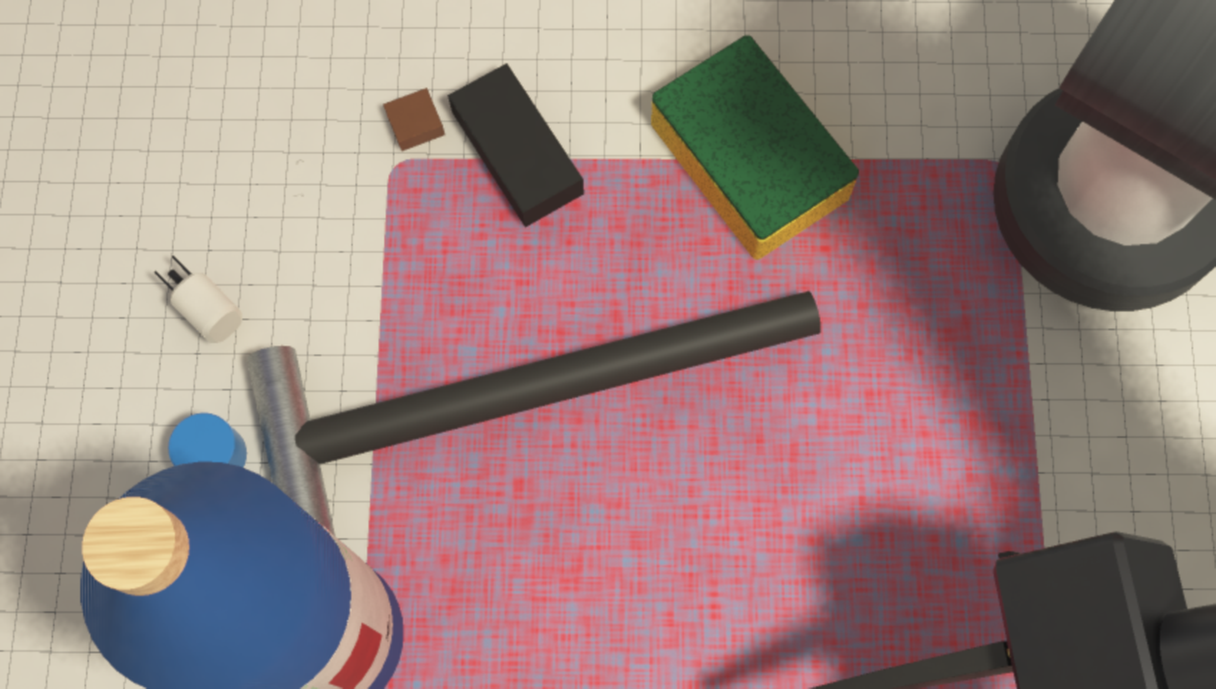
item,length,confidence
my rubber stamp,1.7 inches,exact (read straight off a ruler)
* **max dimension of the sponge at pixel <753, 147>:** 4.4 inches
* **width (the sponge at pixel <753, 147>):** 2.9 inches
